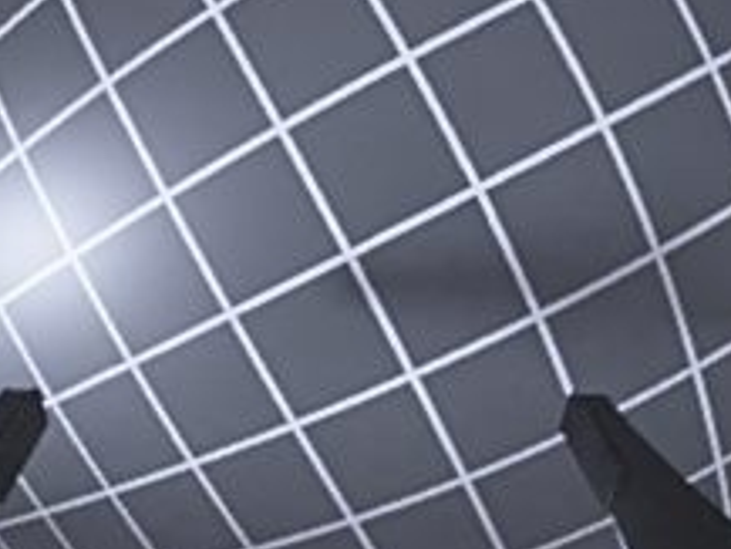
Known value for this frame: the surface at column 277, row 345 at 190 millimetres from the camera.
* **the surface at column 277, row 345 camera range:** 190 millimetres
